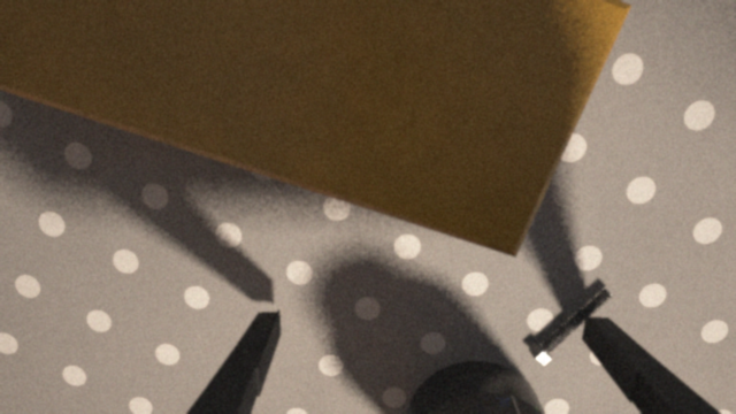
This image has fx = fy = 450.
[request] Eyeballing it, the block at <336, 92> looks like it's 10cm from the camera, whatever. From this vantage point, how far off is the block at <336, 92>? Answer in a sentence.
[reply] Relative to the camera, the block at <336, 92> sits at a depth of 9.1cm.
